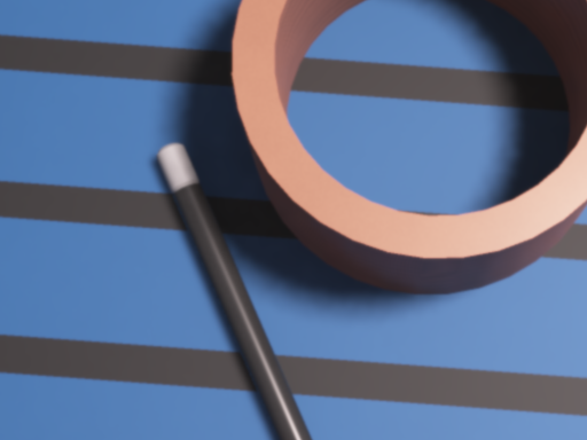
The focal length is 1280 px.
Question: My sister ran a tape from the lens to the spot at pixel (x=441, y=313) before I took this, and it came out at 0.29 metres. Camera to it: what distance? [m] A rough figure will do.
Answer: 0.29 metres

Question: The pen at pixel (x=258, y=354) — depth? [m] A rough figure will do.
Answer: 0.28 metres

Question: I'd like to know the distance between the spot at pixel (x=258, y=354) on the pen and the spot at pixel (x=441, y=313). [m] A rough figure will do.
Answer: 0.04 metres

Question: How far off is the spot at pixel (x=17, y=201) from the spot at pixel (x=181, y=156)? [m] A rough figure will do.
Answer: 0.04 metres

